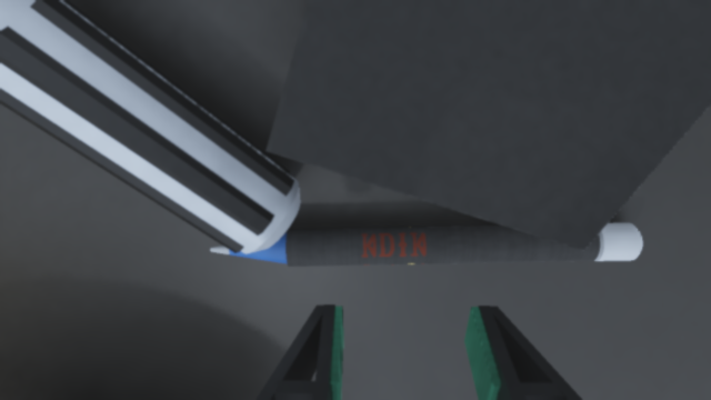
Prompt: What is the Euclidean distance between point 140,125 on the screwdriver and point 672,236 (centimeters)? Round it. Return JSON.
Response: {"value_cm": 13}

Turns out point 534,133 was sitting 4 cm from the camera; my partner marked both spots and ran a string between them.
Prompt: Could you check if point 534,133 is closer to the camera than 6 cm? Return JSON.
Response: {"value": true}

